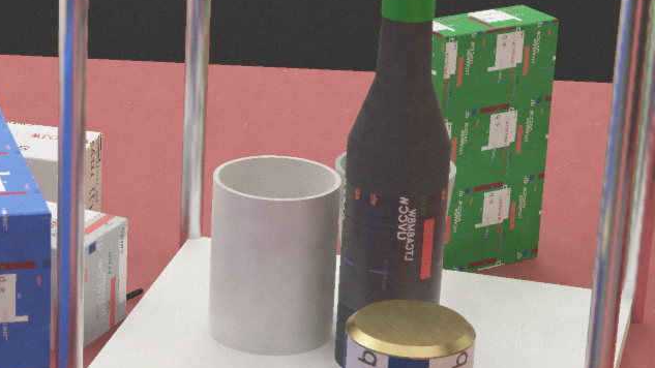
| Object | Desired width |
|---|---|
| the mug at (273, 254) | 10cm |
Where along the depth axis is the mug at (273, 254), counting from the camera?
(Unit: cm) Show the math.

Real size ≈ 7.5 cm
Edges: (210, 252), (335, 259)
Size in the image = √((335 - 210)² + (259 - 252)²) = 125 px
Focal length ≈ 2260 px
Distance = focal length · real size / size in the image = 2260 · 7.5 / 125 = 135.6 cm
